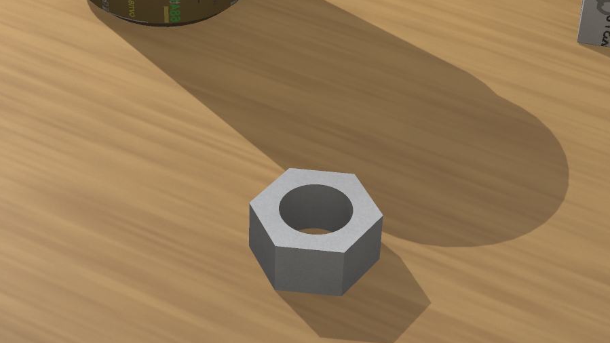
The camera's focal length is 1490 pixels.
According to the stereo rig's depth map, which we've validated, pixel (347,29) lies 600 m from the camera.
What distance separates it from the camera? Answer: That 600 m doesn't fit this picture. I'd estimate 604 mm.
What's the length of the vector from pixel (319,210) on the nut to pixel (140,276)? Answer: 65 mm.
